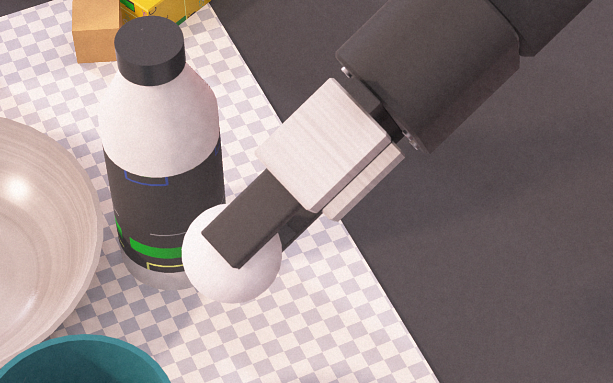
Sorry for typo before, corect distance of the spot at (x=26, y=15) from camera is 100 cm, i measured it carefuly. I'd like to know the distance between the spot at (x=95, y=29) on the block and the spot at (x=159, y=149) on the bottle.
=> 20.6 cm
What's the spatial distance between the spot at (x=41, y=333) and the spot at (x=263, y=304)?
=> 12.5 cm
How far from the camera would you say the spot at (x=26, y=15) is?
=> 100 cm
